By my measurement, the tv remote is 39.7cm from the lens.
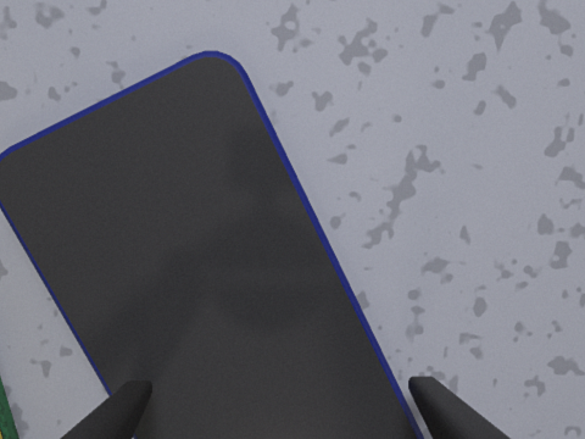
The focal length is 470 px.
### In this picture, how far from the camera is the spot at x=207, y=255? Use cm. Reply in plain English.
The depth is 12.9 centimeters.

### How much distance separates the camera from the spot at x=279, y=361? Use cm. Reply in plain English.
Close to 13.4 centimeters.

